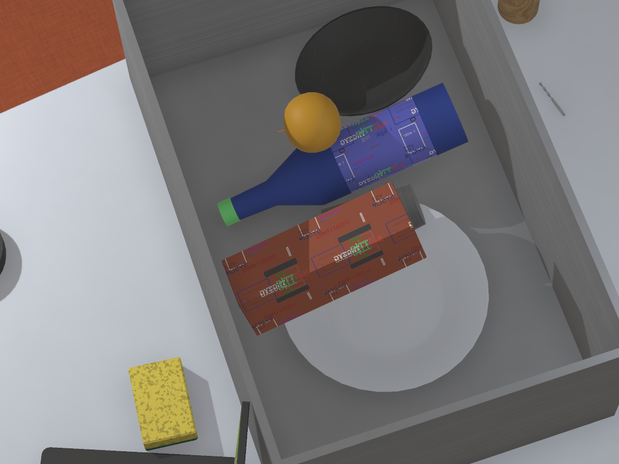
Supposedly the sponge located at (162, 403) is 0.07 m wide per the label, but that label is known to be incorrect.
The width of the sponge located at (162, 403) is 0.06 m.
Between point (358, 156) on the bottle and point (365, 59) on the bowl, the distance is 0.17 m.
